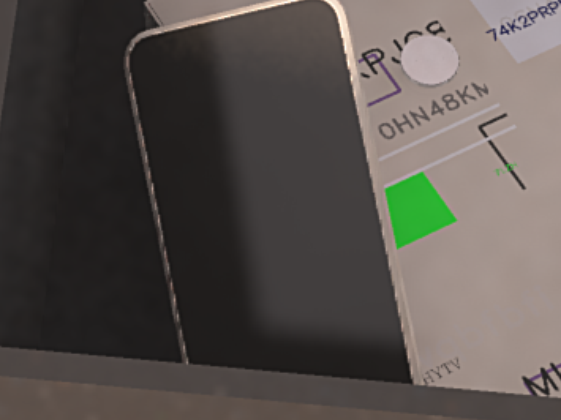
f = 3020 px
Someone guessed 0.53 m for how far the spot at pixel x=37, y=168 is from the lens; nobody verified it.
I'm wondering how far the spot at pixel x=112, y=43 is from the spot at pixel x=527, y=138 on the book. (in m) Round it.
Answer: Approximately 0.18 m
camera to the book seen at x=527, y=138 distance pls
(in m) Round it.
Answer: Approximately 0.96 m
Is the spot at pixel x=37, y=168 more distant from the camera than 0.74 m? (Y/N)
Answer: Y
